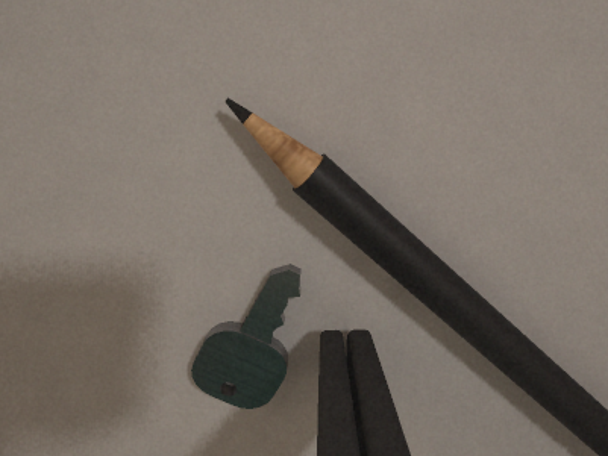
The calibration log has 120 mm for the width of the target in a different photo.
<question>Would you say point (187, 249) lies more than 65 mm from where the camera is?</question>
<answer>yep</answer>
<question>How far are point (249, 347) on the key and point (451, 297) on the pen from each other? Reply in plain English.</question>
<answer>I get 44 mm.</answer>
